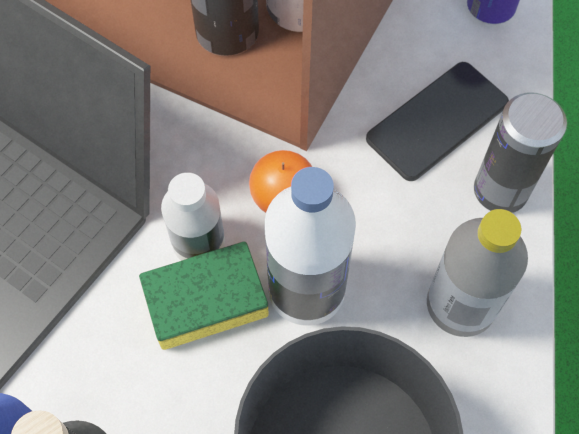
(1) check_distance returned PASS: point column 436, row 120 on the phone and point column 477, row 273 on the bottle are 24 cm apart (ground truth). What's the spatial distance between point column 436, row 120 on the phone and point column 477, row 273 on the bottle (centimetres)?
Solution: No need to estimate: it's 24 cm.
